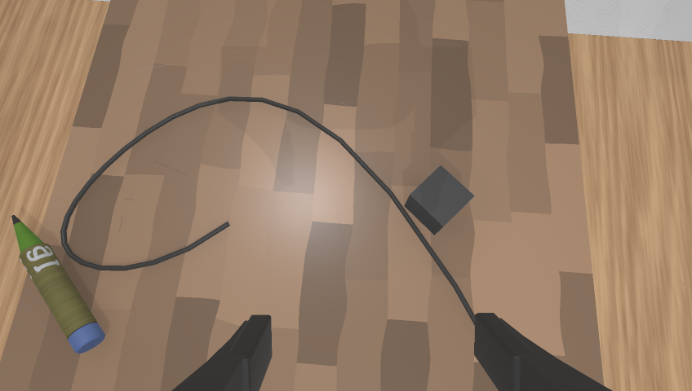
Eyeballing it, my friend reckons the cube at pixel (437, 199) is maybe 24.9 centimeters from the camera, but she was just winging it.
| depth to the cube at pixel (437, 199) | 24 centimeters. |
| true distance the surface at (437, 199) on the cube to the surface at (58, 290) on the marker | 24.7 centimeters. |
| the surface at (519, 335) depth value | 11.9 centimeters. |
